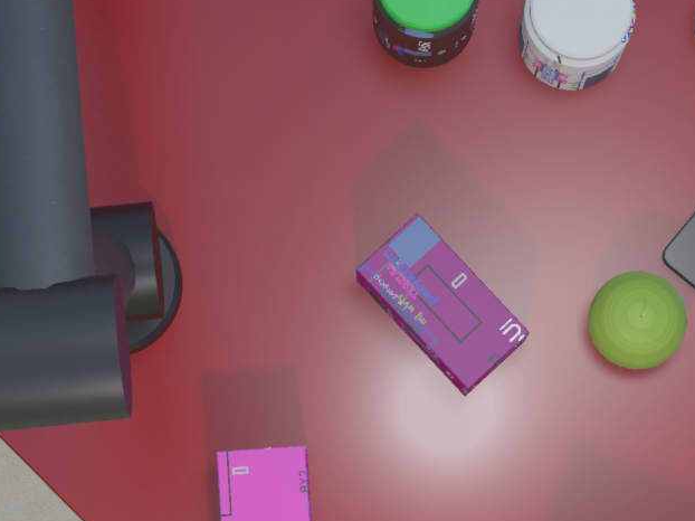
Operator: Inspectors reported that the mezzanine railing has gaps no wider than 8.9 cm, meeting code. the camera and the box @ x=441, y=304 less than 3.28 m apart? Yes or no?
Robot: yes
